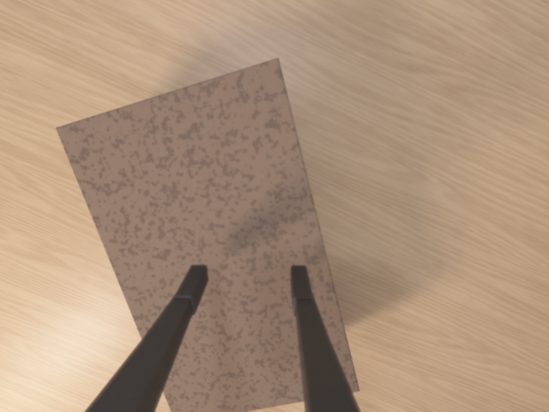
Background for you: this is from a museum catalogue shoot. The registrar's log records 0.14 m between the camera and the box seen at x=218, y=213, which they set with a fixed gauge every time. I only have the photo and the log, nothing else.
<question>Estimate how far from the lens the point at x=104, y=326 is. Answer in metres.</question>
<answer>The camera is 0.226 m from the point at x=104, y=326.</answer>
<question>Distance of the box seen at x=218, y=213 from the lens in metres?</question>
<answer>The camera is 0.14 m from the box seen at x=218, y=213.</answer>
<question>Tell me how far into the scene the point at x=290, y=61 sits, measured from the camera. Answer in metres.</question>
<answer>That's 0.178 m.</answer>
